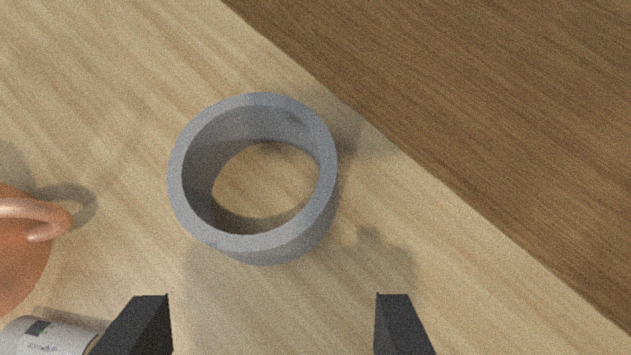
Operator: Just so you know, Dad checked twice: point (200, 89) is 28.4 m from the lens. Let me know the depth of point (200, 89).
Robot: I think there's been a mix-up: it looks like 28.4 cm, not 28.4 m.
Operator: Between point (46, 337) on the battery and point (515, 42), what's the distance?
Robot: Roughly 112.9 cm.
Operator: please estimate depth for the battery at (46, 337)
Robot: Roughly 20.3 cm.
